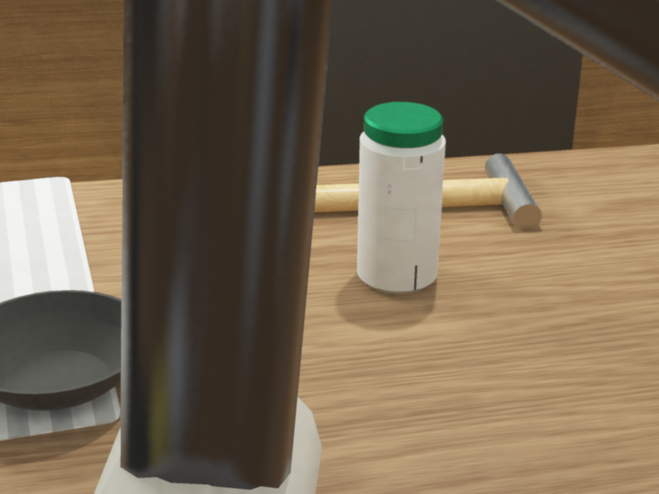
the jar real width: 65 mm
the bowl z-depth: 888 mm
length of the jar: 152 mm
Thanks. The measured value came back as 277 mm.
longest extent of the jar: 277 mm
